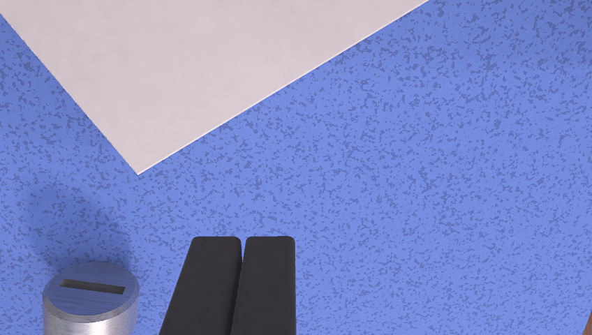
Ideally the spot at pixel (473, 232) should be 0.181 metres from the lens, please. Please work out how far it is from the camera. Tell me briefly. Close to 0.211 metres.
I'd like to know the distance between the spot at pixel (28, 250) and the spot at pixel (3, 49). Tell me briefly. Around 0.091 metres, point to point.
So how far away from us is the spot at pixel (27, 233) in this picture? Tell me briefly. The spot at pixel (27, 233) sits about 0.198 metres away.
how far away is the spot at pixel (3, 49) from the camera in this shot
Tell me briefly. 0.165 metres.
